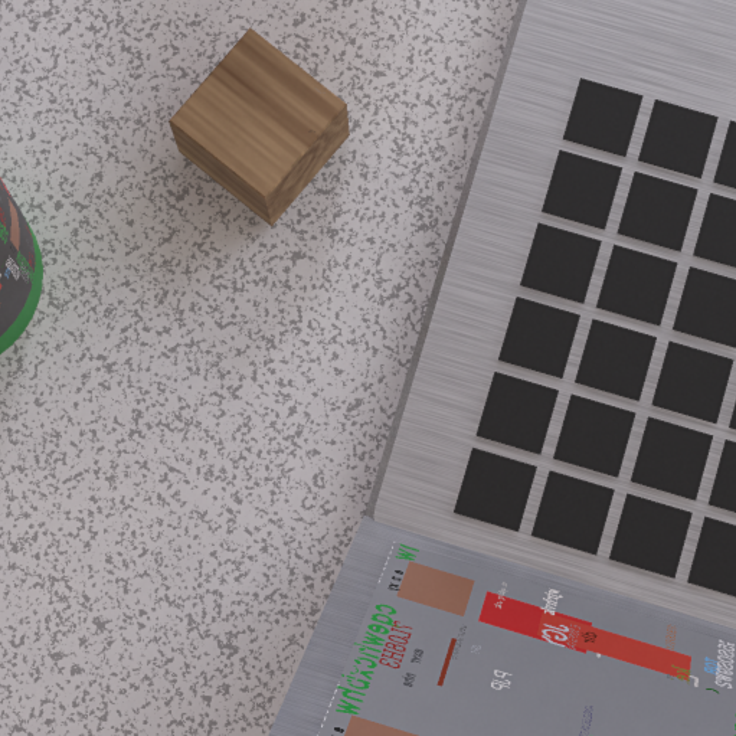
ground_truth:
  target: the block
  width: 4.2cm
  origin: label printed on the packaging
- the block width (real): 4.2cm
